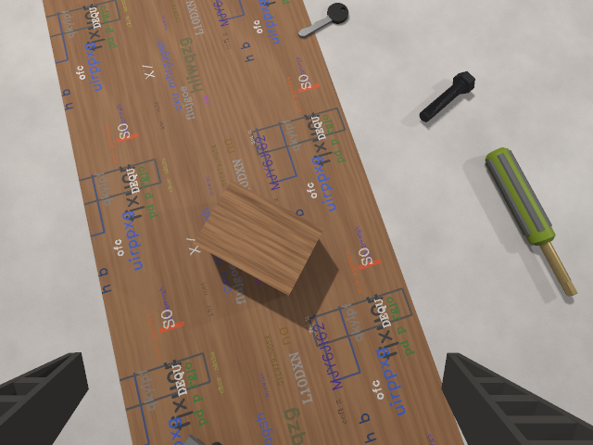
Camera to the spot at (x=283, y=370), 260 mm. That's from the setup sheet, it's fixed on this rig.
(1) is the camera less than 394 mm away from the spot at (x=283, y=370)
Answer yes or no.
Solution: yes
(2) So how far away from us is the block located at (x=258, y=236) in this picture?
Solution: 232 mm
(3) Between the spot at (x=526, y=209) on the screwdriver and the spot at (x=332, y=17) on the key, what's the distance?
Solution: 239 mm
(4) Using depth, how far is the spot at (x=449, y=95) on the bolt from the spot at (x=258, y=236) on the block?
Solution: 207 mm
